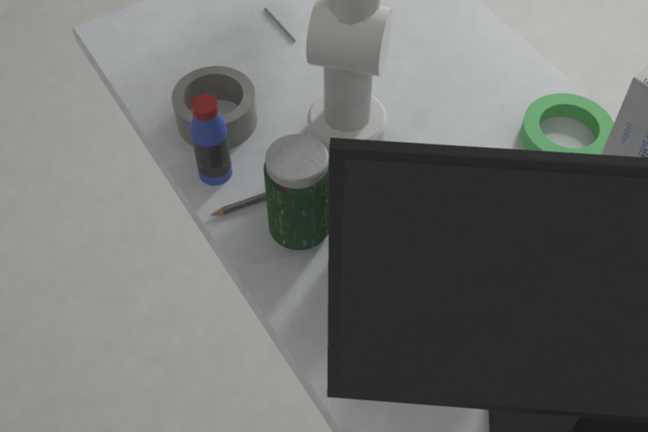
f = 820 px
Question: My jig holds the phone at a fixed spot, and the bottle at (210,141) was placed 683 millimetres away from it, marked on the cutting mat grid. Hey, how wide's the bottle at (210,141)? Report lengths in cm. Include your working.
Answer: Distance = 68.3 cm (given)
Edges: (192, 143), (227, 136)
Span in pixels = √((227 − 192)² + (143 − 136)²) = 36 px
True span = distance × span in pixels / focal length = 68.3 × 36 / 820 = 3.0 cm
